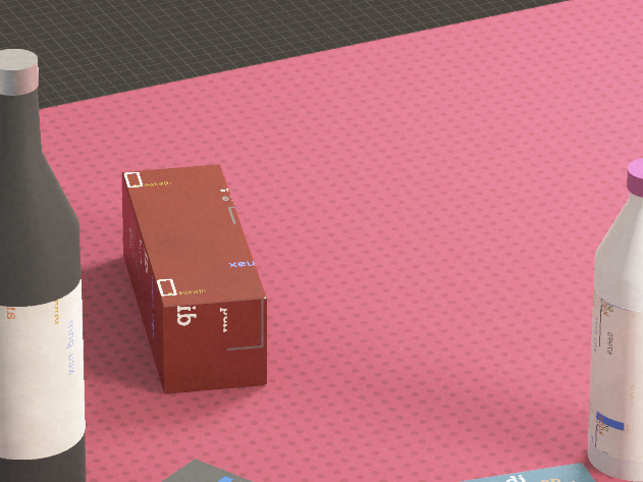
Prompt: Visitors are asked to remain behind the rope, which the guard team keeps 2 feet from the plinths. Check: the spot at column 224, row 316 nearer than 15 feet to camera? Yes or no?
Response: Yes.

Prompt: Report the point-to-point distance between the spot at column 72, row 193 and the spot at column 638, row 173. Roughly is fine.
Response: 2 feet.

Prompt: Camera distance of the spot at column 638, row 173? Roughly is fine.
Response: 9 feet.

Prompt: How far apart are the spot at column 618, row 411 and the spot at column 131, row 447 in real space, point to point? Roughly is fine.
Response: 1 foot.

